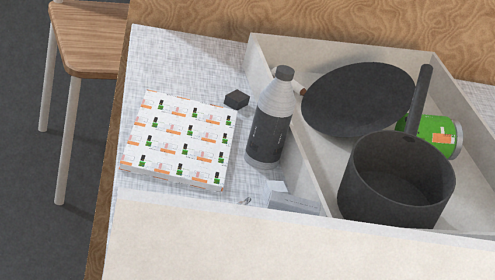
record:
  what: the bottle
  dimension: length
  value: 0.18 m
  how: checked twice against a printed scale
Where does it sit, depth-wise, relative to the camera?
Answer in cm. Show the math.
Actual span ≈ 18.0 cm (given)
Edges: (259, 168), (286, 66)
Apparent span = √((286 − 259)² + (168 − 66)²) = 106 px
Focal length ≈ 940 px
Depth = focal length × actual span ÷ apparent span = 940 × 18.0 ÷ 106 = 159.6 cm
